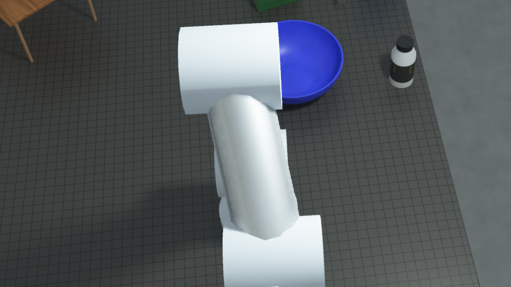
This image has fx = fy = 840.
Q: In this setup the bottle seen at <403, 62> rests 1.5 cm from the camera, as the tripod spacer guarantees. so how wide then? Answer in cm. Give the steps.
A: 1.5 cm can't be right, so I'll go by the picture.
Distance from the camera ~ 150.1 cm
Endpoints: (391, 60), (414, 63)
Size in pixels = sqrt((414 - 391)**2 + (63 - 60)**2) = 23 px
Actual size = distance from the camera * size in pixels / focal length = 150.1 * 23 / 840 = 4.1 cm
